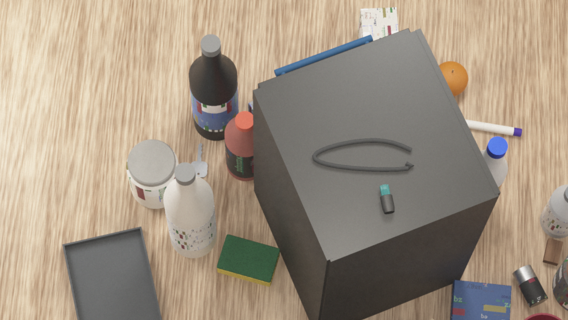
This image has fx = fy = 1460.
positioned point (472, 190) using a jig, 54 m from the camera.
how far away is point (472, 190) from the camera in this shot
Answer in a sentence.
I think there's been a mix-up: it looks like 1.98 m, not 54 m.
